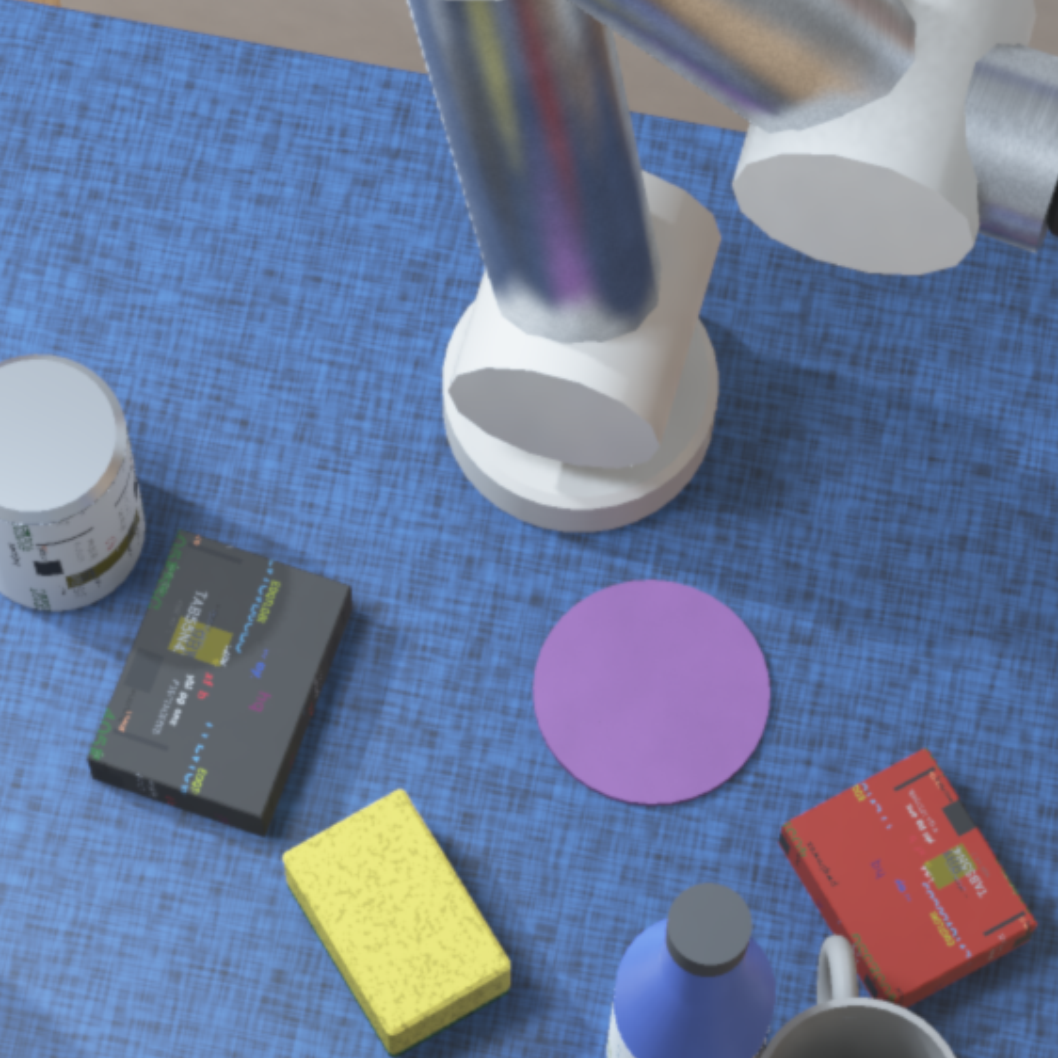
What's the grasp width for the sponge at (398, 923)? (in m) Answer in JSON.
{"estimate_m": 0.06}
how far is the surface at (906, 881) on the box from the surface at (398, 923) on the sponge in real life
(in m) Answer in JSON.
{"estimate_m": 0.21}
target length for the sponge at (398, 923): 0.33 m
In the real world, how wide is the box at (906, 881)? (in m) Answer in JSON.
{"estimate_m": 0.07}
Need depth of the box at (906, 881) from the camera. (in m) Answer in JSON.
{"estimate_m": 1.69}
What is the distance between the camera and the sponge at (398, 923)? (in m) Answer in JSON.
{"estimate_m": 1.68}
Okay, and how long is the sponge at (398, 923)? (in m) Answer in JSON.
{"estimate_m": 0.09}
